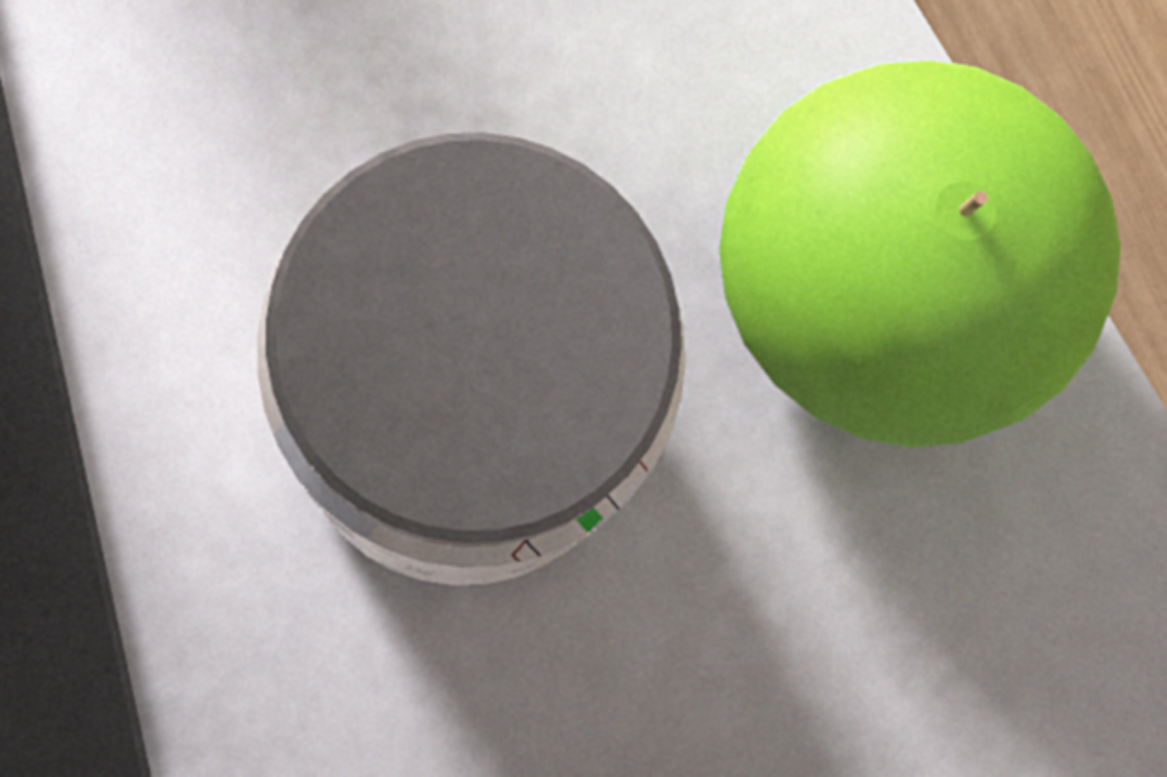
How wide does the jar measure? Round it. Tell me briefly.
Around 8 cm across.
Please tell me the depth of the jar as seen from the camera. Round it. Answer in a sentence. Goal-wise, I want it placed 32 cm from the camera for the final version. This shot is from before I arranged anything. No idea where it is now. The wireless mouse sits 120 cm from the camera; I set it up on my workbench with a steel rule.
The camera is 31 cm from the jar.
